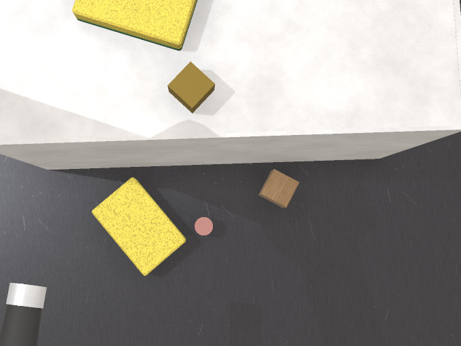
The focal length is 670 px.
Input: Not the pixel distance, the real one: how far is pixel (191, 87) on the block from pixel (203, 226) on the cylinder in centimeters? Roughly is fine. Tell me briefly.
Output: ~33 cm
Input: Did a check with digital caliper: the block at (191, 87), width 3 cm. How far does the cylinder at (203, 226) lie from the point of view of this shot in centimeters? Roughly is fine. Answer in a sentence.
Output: The depth is 80 cm.
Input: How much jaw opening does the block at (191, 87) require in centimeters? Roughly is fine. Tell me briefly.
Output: Based on your figure, 3 cm.
